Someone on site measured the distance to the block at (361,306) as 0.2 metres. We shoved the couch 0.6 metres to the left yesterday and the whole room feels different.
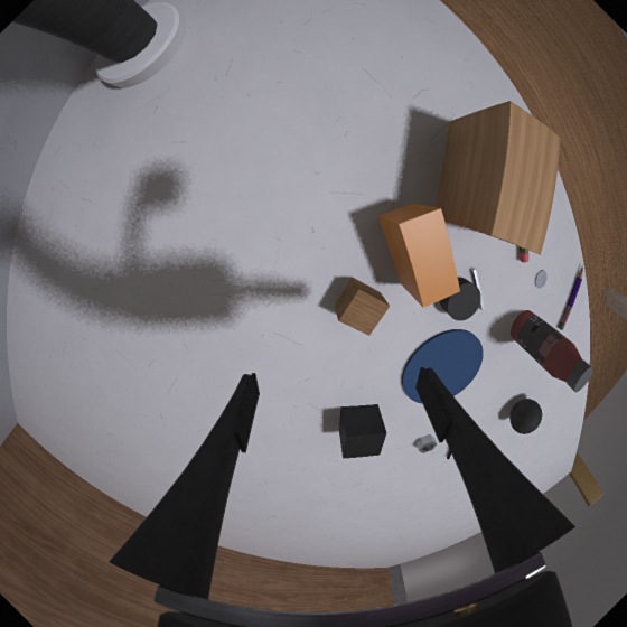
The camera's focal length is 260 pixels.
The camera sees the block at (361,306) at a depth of 0.2 metres.
